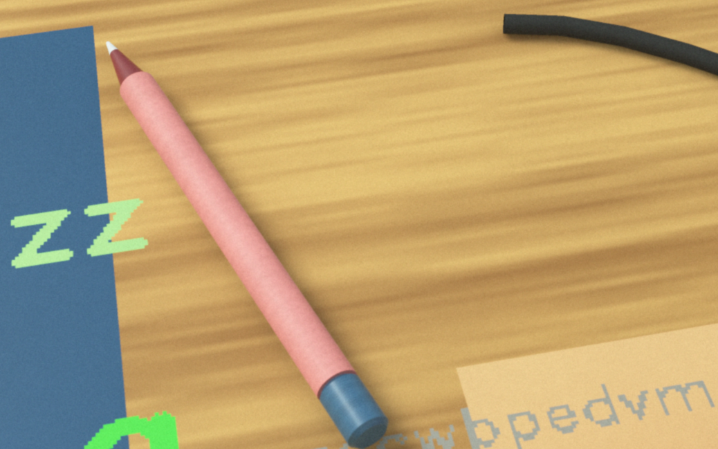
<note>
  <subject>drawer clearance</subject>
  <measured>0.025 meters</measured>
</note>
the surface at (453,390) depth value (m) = 0.23
